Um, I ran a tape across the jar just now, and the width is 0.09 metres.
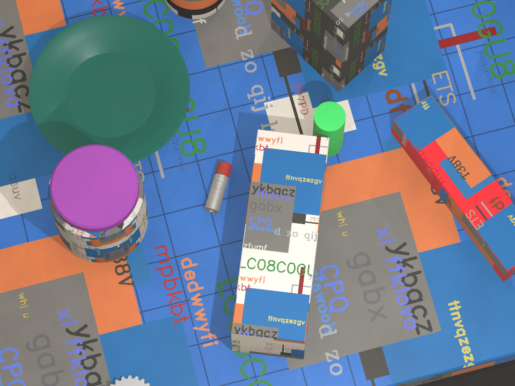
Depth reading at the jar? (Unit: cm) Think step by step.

Physical size = 9.0 cm, as given
Endpoints: (52, 212), (144, 194)
Size in pixels = √((144 - 52)² + (212 - 194)²) = 94 px
Focal length ≈ 2100 px
Distance = focal length · physical size / size in pixels = 2100 · 9.0 / 94 = 201.1 cm
